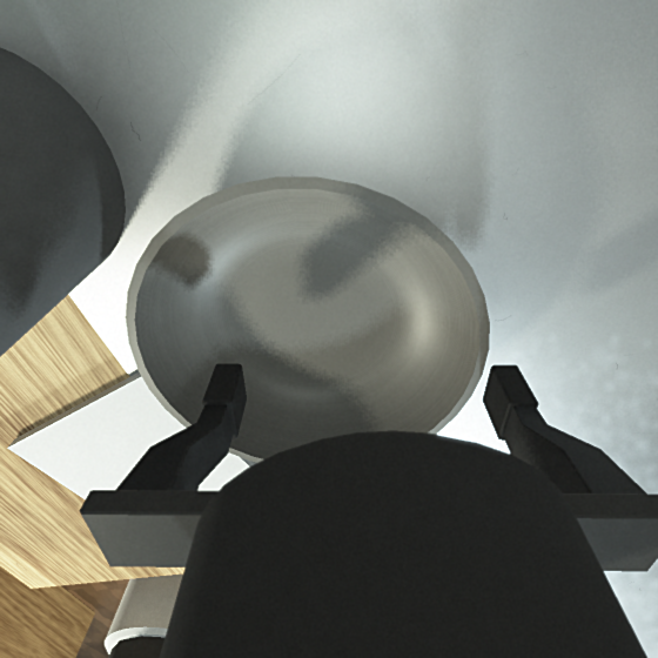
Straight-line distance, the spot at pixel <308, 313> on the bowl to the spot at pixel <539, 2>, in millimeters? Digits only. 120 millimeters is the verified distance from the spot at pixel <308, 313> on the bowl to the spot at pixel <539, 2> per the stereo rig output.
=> 120
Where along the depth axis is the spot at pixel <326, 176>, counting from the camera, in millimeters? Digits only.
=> 146
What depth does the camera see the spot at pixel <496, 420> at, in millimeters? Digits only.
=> 148
